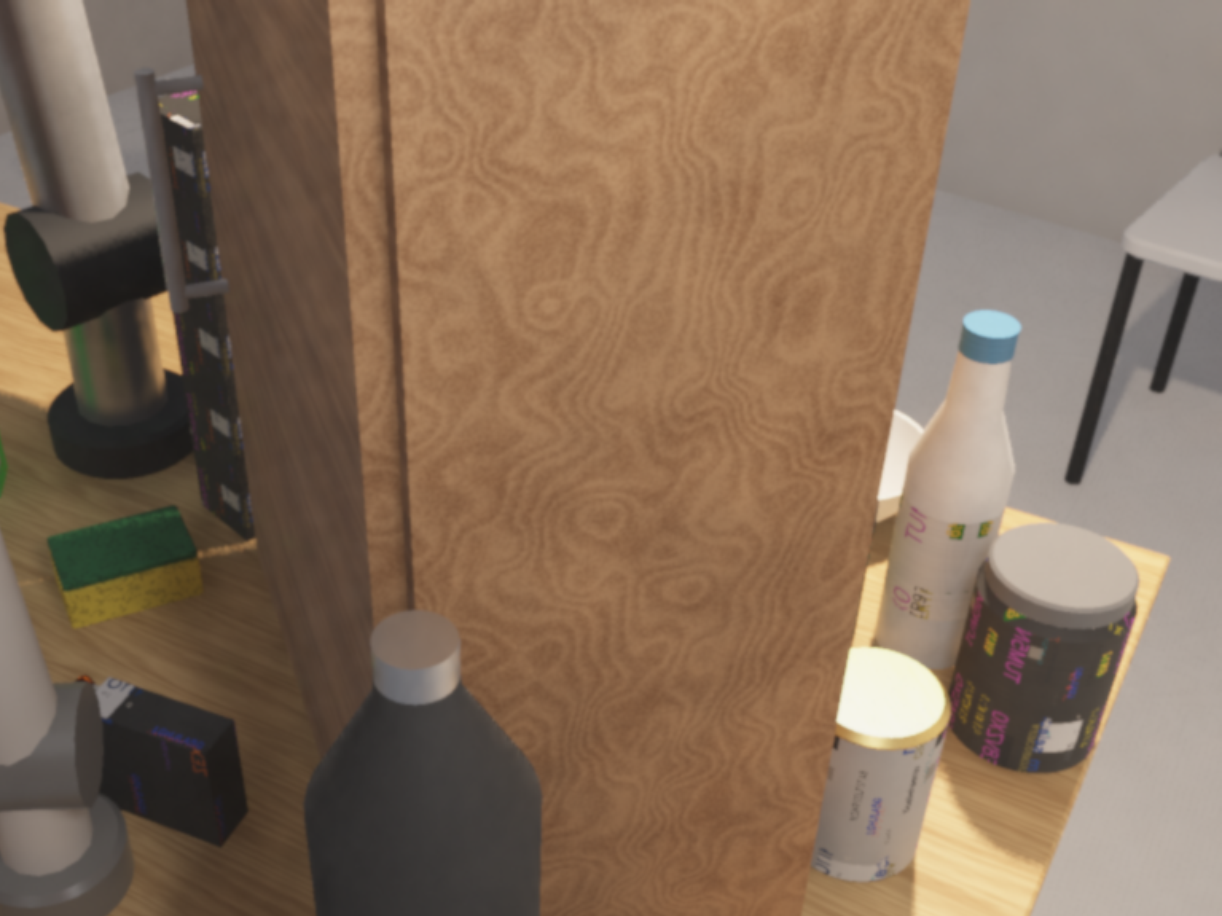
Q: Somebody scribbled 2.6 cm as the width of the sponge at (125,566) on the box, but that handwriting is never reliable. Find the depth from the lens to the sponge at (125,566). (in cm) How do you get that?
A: True span ≈ 9.2 cm
Edge pixels: (57, 583), (195, 546)
Span in the image = √((195 − 57)² + (583 − 546)²) = 143 px
Focal length ≈ 1480 px
Depth = focal length × true span ÷ span in the image = 1480 × 9.2 ÷ 143 = 95.2 cm
